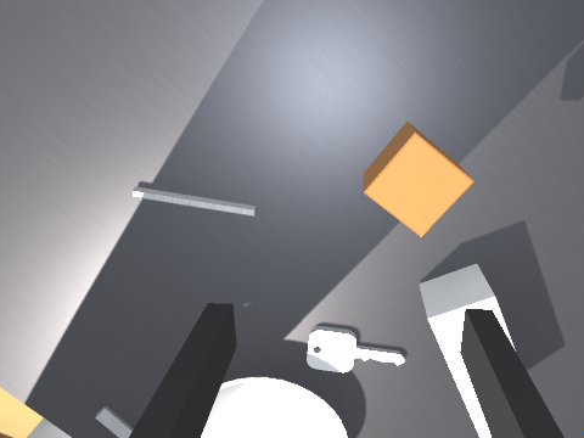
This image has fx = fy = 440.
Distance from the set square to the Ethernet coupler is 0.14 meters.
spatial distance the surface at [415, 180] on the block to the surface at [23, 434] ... 1.54 meters.
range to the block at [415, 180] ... 0.16 meters.
